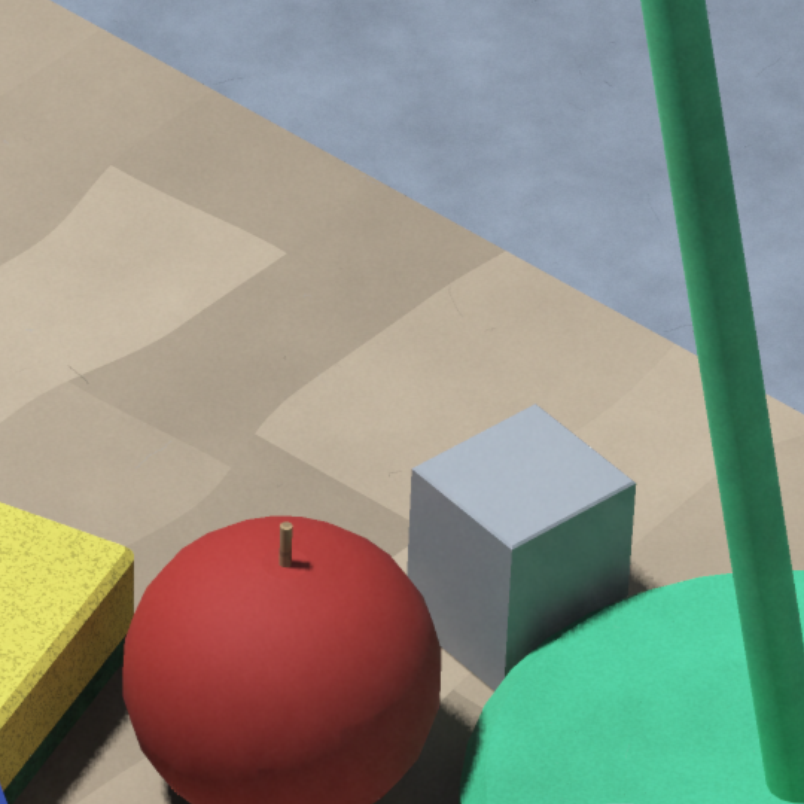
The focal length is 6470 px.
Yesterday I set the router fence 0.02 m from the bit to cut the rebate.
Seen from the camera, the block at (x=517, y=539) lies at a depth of 1.3 m.
